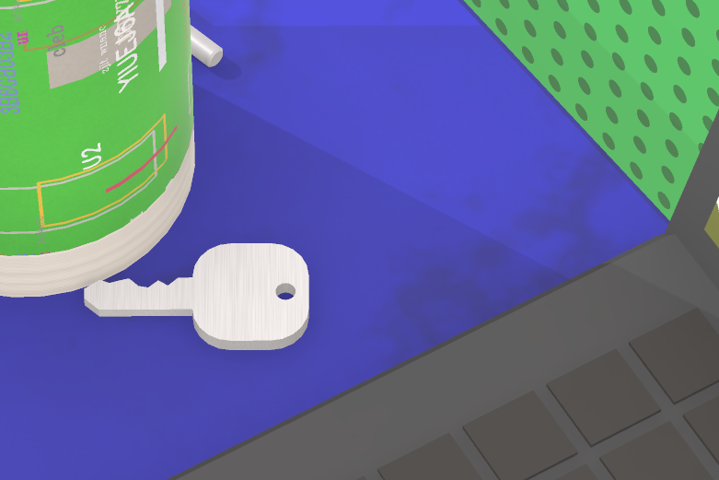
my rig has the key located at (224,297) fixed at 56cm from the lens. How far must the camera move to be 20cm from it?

36cm

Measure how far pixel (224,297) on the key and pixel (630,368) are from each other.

6.5cm

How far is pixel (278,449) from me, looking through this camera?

53.6cm

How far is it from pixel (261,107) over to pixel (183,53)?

4.2cm

